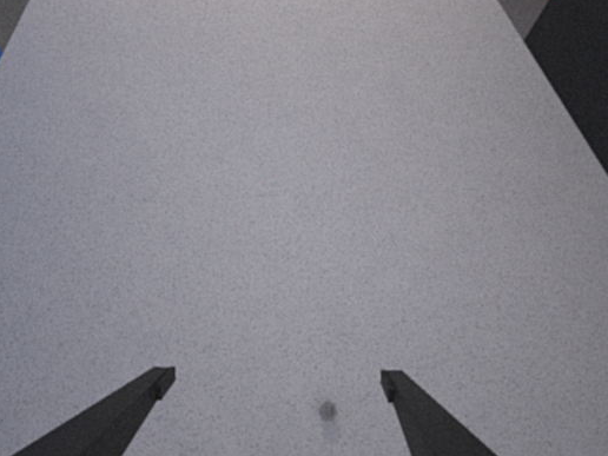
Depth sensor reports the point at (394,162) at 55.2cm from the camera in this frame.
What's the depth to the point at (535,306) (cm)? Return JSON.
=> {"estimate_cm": 44.2}
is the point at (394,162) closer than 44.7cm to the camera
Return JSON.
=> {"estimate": false}
